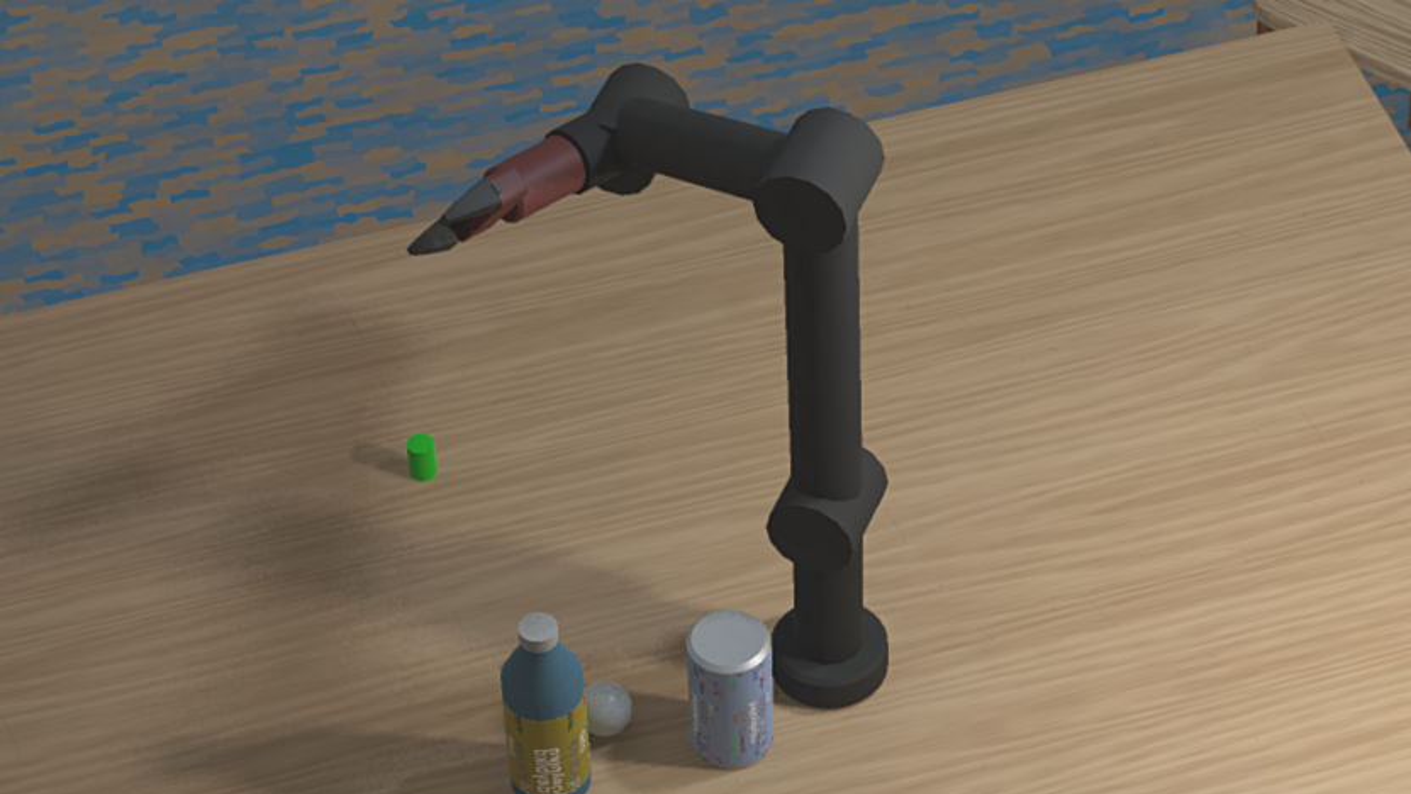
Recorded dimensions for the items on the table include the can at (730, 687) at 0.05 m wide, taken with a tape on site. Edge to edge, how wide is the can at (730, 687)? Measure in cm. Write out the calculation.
Actual size ≈ 5.0 cm (as stated)
No estimate is needed, so the answer is 5.0 cm.
